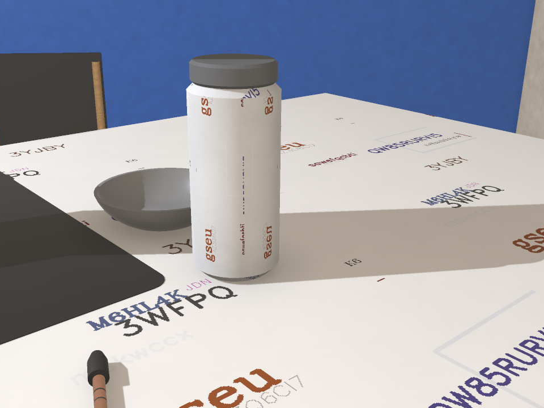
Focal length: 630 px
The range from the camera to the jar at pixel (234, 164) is 16.2 inches.
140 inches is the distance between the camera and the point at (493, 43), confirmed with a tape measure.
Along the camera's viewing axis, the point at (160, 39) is 127.3 inches out.
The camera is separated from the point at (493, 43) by 140 inches.
